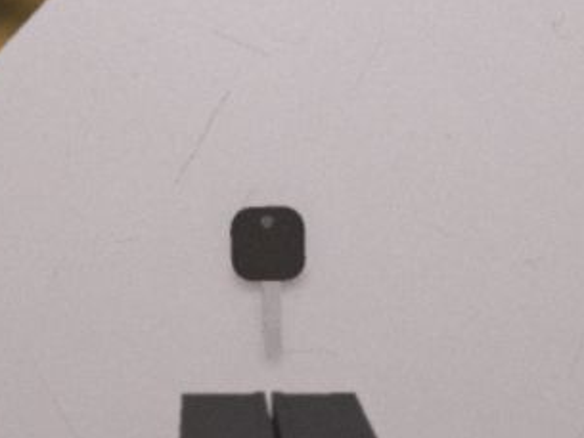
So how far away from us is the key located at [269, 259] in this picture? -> 249 millimeters.
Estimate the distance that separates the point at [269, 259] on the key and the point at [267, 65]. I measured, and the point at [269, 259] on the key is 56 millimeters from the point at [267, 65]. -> 56 millimeters.
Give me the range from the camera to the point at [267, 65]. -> 241 millimeters.
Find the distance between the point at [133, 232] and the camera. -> 249 millimeters.
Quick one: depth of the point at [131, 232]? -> 248 millimeters.
